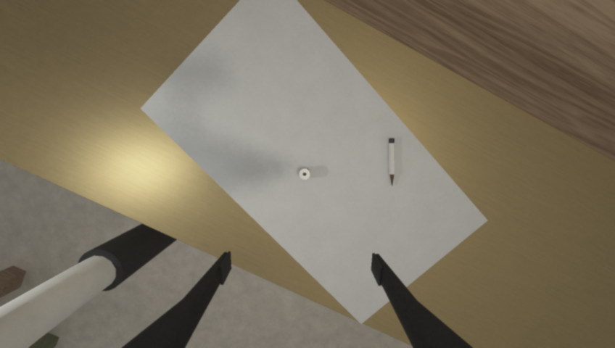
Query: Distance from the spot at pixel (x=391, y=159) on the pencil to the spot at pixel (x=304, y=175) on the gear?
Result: Roughly 16.6 cm in a straight line.
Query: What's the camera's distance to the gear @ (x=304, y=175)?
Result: It's 43.9 cm away.
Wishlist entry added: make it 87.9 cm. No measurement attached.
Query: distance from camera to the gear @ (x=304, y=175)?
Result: Maybe 43.9 cm.
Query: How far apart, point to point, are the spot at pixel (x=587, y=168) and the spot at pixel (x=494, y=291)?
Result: ~29.8 cm
